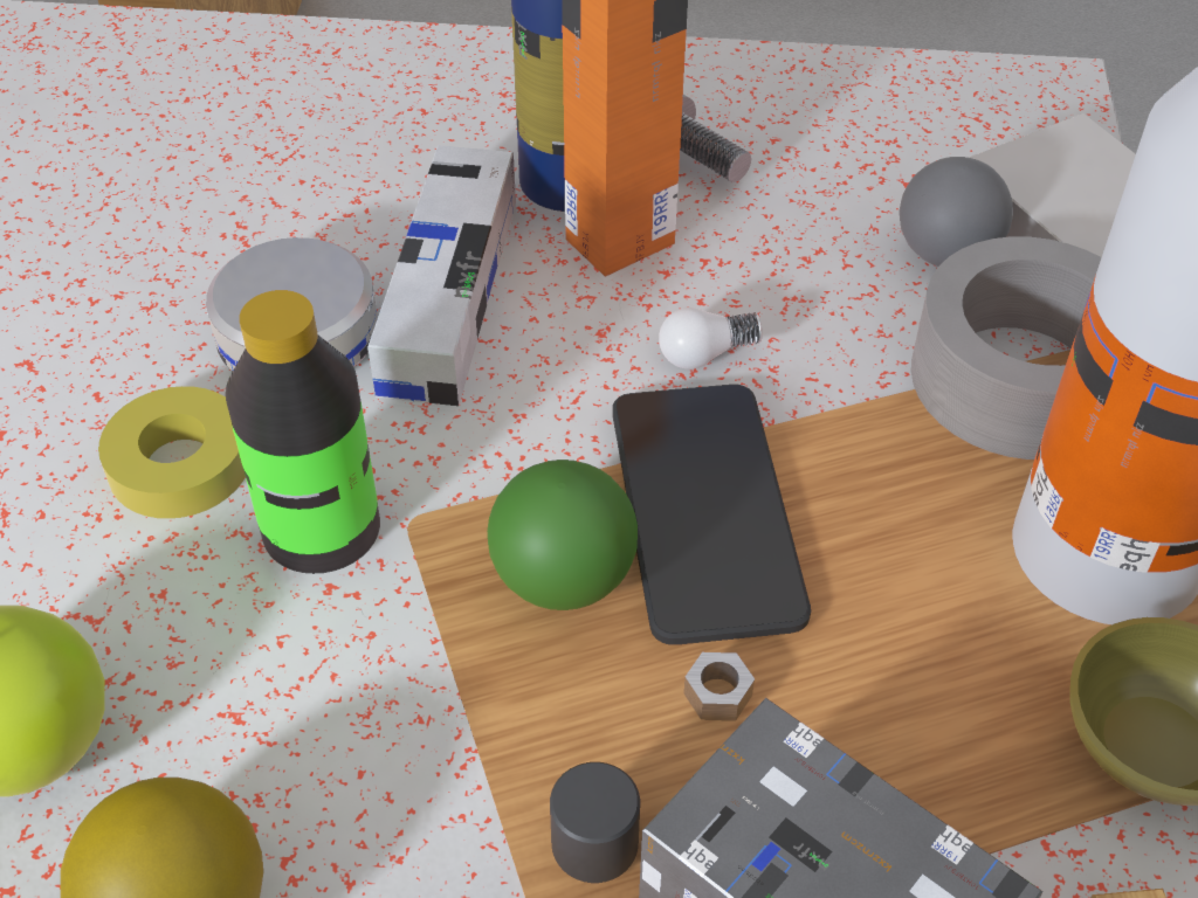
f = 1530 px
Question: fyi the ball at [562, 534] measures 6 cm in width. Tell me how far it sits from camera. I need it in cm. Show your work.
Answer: True span ≈ 6.0 cm (your figure)
Endpoints: (487, 534), (637, 534)
Span in the image = 637 - 487 = 150 px
Depth = focal length * true span / span in the image = 1530 * 6.0 / 150 = 61.2 cm
